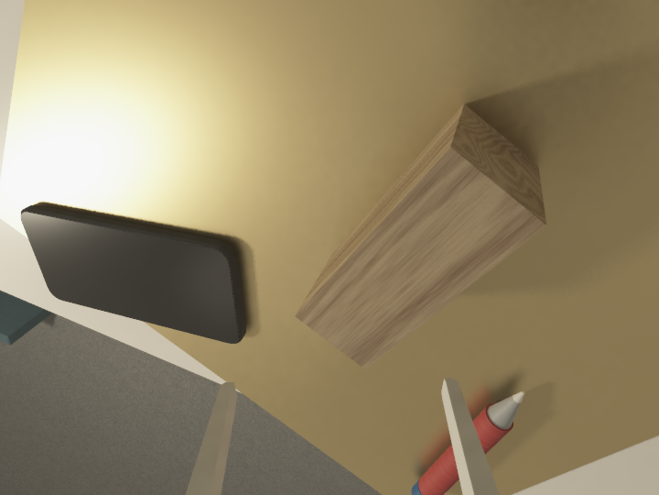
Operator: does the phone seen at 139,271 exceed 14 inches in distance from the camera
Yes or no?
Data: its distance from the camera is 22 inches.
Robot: yes
